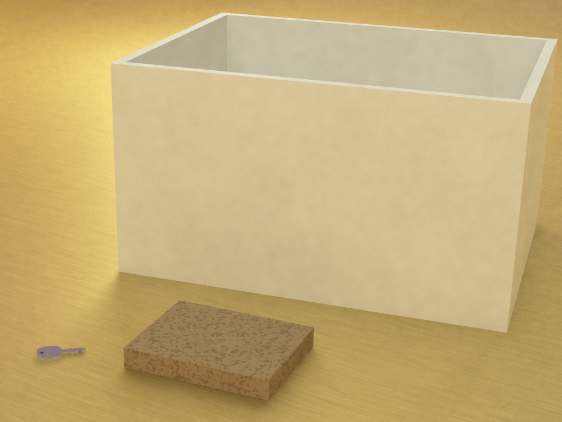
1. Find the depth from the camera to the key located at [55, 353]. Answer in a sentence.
The scene depth at the key located at [55, 353] is 0.931 m.
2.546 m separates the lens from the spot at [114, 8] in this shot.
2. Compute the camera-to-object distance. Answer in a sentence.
The camera is separated from the spot at [114, 8] by 2.546 m.
